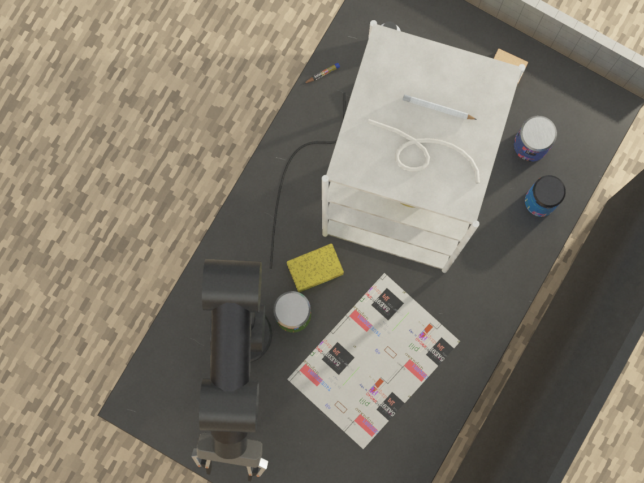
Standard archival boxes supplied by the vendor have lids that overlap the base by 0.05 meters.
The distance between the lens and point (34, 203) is 3.93 meters.
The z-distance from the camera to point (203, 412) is 2.5 meters.
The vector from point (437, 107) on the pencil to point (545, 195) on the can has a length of 0.57 meters.
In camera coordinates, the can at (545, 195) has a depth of 2.84 meters.
